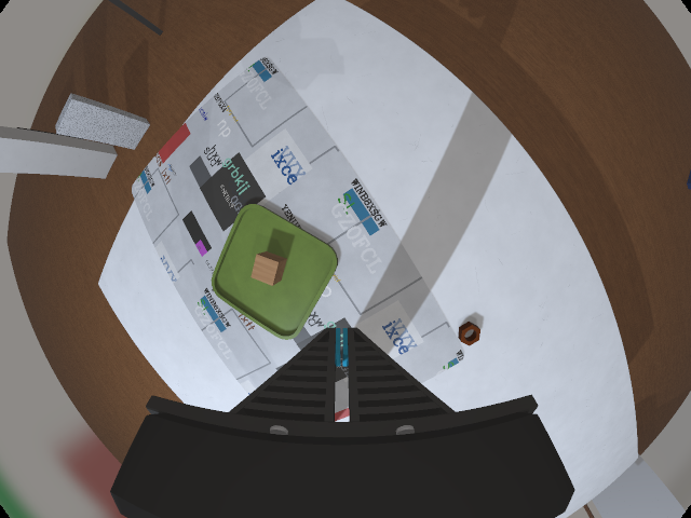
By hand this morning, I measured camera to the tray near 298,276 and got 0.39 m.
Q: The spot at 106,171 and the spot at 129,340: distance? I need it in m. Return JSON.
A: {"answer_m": 1.201}
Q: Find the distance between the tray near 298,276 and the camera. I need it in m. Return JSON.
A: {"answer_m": 0.39}
